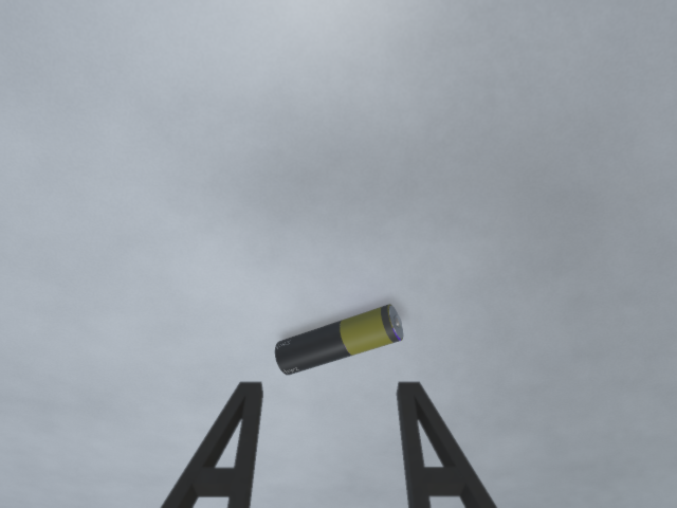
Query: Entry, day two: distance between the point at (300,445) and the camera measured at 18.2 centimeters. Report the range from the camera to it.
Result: It's 18.2 centimeters away.
